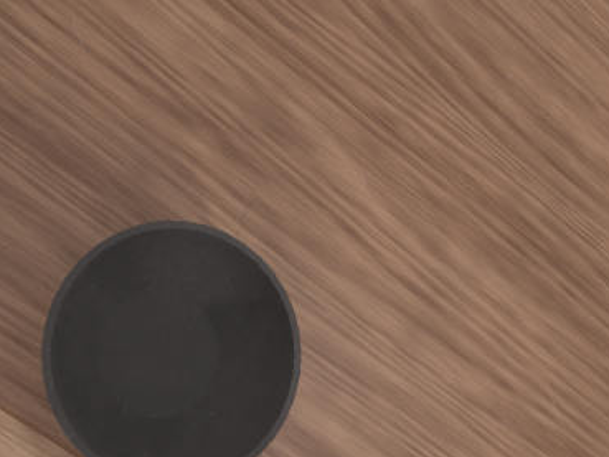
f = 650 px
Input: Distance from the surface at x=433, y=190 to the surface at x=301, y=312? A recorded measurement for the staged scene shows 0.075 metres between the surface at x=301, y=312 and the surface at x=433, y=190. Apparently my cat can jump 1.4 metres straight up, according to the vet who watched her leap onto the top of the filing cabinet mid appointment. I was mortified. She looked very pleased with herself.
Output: 0.075 metres
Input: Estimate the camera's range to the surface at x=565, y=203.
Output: 0.289 metres
